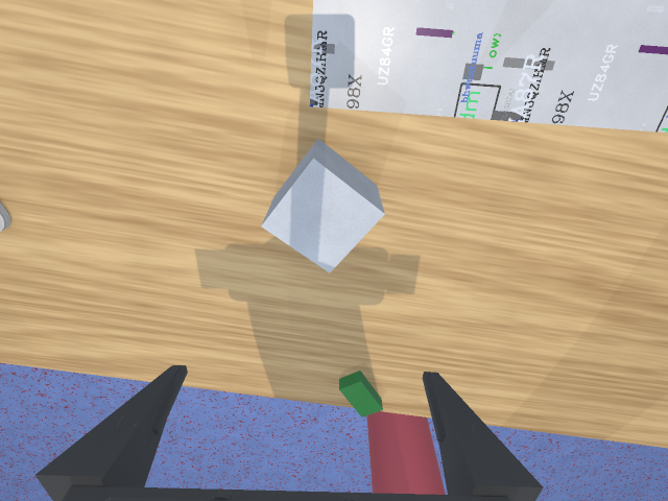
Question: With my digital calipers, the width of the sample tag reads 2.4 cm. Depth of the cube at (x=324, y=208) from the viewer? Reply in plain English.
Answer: The distance from the camera to the cube at (x=324, y=208) is 18.2 cm.

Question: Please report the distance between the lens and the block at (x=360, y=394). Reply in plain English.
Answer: The z-distance from the camera to the block at (x=360, y=394) is 29.5 cm.

